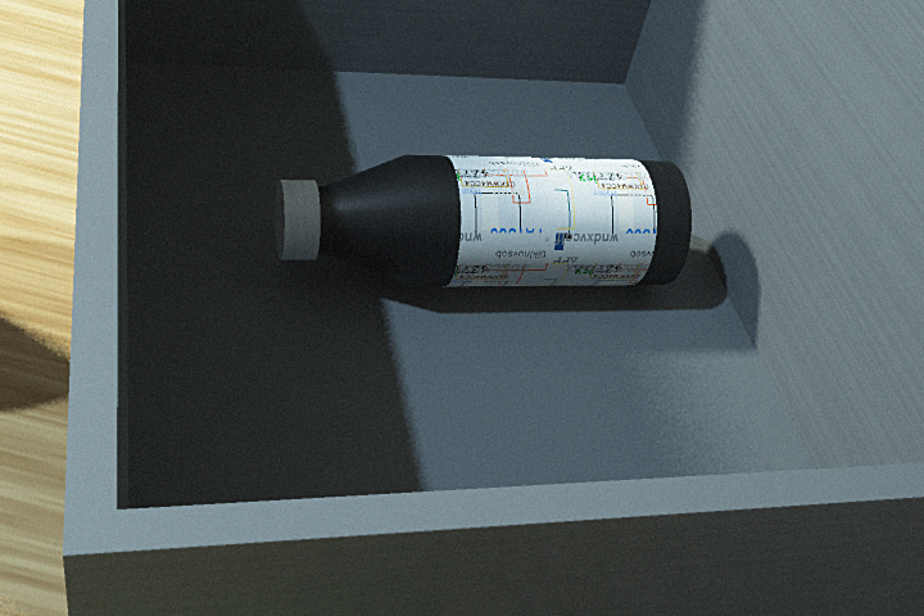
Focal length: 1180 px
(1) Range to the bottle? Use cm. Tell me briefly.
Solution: Maybe 43.9 centimetres.
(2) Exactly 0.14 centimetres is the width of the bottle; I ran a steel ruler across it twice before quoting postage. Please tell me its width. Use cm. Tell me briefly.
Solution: I think there's been a mix-up: it looks like 4.9 centimetres, not 0.14 centimetres.
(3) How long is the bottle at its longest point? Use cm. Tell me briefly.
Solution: I make the bottle about 16 centimetres.
